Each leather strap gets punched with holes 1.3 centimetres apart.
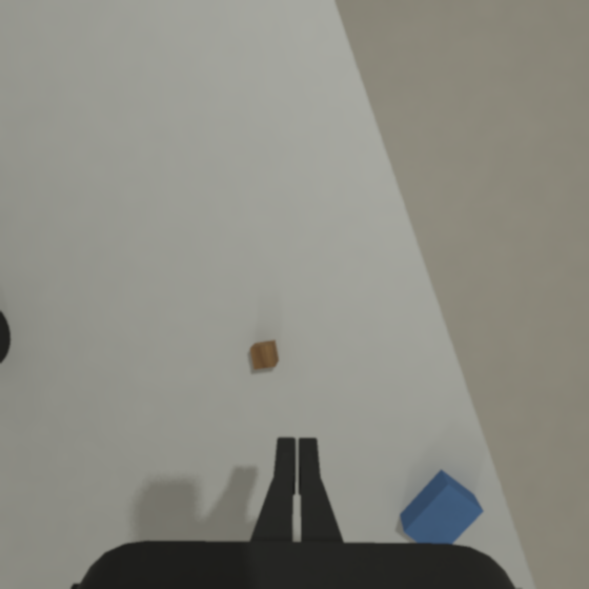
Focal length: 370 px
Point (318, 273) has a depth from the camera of 36.9 centimetres.
